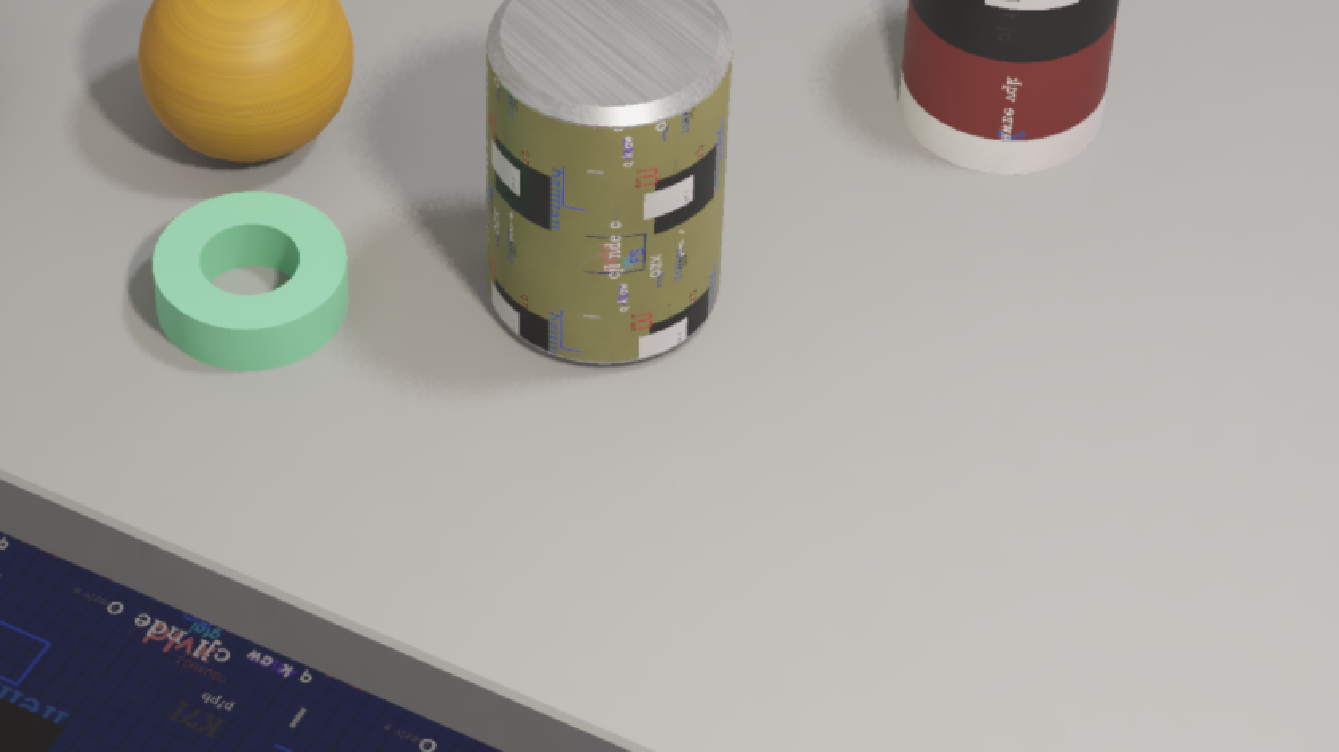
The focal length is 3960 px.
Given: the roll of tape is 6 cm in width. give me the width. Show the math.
Real span ≈ 6.0 cm (your figure)
Answer: 6.0 cm
